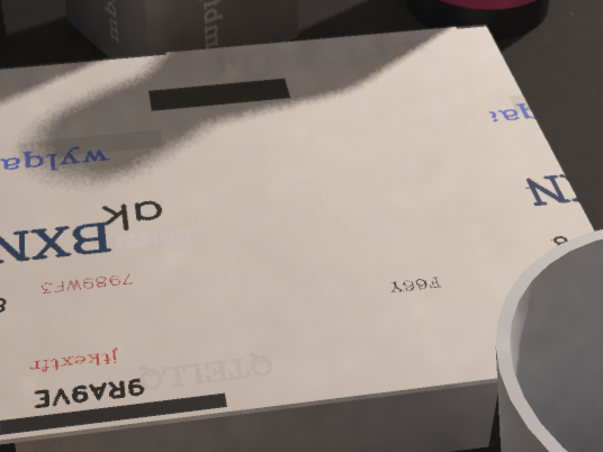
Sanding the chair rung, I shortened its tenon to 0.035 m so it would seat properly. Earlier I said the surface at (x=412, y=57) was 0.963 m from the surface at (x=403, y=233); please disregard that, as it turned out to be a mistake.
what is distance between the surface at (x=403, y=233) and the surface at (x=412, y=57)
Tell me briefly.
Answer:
~0.096 m
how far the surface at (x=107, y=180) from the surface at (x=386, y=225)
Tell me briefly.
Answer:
Approximately 0.091 m.
